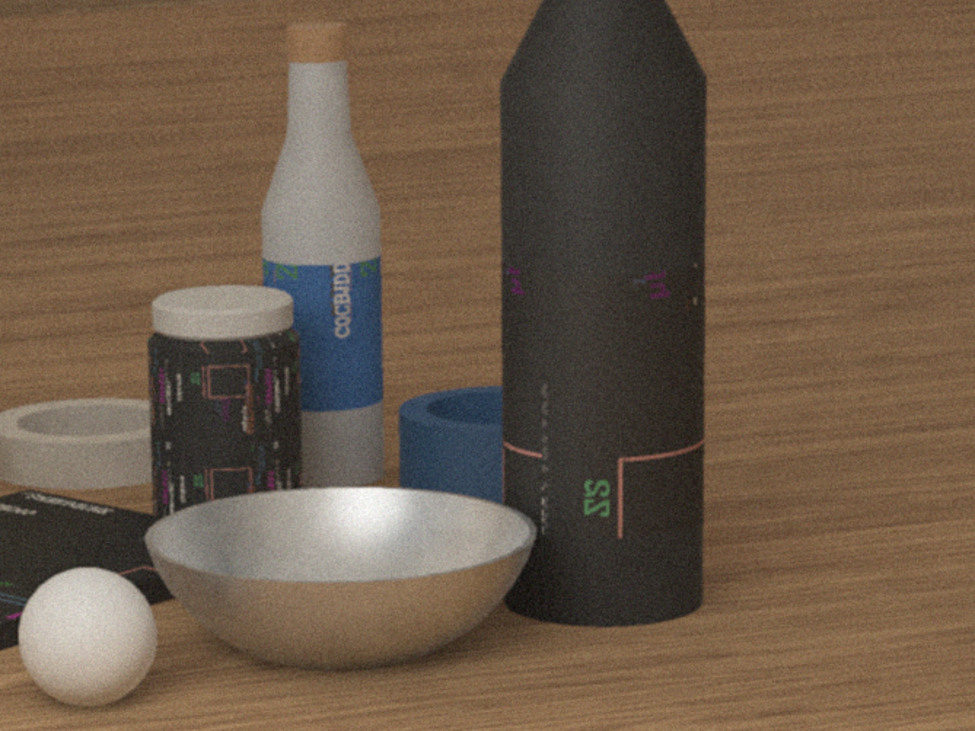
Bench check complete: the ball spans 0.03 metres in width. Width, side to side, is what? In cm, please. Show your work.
True size ≈ 3.0 cm (given)
So the width is 3.0 cm.
